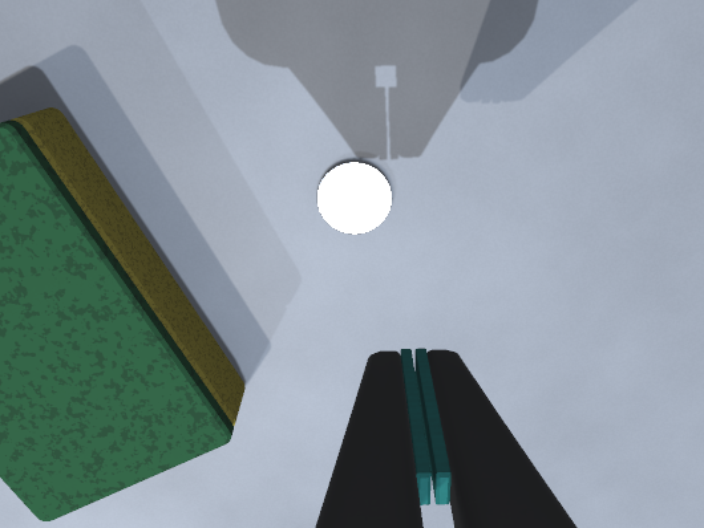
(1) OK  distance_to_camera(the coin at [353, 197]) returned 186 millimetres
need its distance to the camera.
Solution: 186 millimetres
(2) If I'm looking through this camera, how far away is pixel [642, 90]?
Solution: approx. 176 millimetres
